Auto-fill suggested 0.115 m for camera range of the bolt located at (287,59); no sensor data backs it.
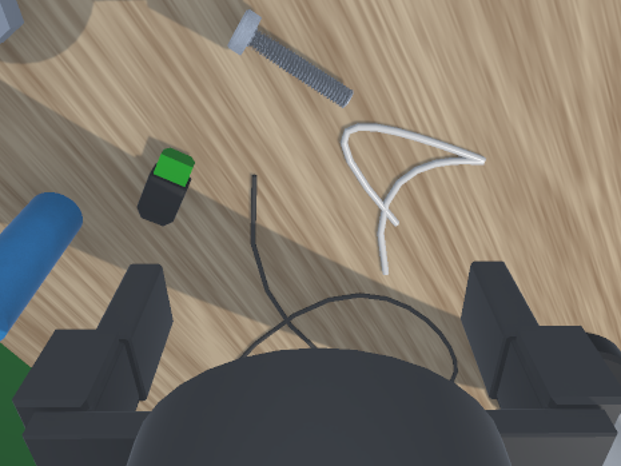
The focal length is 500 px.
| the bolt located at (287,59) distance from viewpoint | 0.226 m |
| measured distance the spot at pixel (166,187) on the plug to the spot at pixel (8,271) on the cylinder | 0.08 m |
